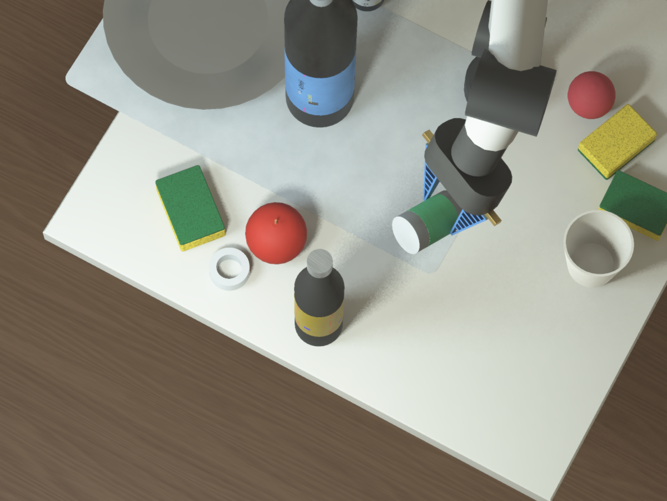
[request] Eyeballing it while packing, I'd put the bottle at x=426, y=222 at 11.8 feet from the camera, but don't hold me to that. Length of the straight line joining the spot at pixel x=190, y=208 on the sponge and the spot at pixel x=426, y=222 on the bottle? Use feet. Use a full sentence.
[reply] The distance from the spot at pixel x=190, y=208 on the sponge to the spot at pixel x=426, y=222 on the bottle is 1.6 feet.
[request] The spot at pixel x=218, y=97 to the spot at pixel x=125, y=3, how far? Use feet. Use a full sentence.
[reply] Taking depth into account, the spot at pixel x=218, y=97 and the spot at pixel x=125, y=3 are 0.6 feet apart.
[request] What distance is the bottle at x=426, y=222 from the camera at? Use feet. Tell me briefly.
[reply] The depth of the bottle at x=426, y=222 is 8.6 feet.
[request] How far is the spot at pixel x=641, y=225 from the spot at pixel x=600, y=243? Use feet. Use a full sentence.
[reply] The vector from the spot at pixel x=641, y=225 to the spot at pixel x=600, y=243 has a length of 0.2 feet.
